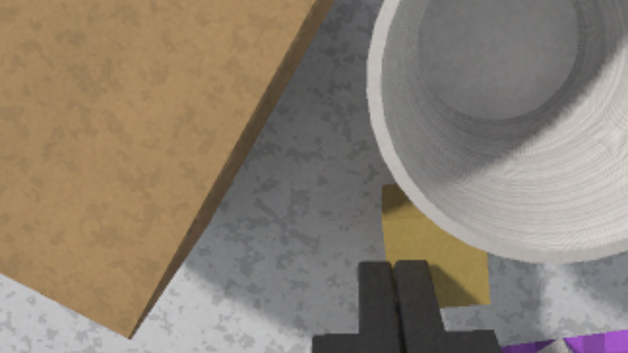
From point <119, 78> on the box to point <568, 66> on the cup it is 5.5 inches.
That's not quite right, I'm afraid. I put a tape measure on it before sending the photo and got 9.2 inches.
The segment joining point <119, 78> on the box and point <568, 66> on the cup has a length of 9.2 inches.
